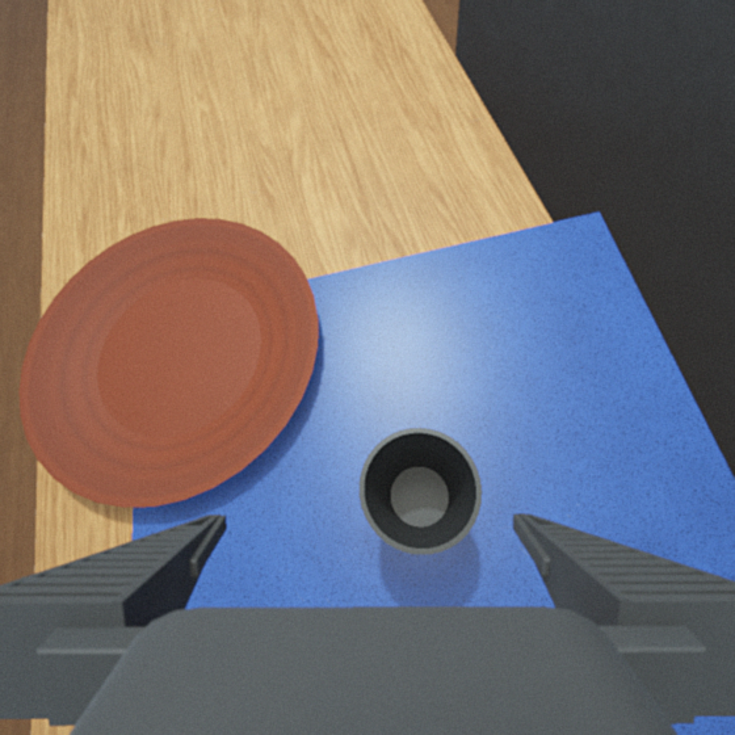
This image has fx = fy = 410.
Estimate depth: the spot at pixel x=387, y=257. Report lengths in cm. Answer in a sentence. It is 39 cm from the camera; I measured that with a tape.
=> No need to estimate: it's 39 cm.
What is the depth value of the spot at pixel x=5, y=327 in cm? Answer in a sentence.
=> It's 134 cm away.
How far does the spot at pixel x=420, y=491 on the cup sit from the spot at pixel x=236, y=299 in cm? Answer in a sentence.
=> It comes to 24 cm.
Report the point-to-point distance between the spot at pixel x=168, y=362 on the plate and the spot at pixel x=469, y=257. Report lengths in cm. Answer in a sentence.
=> I get 29 cm.
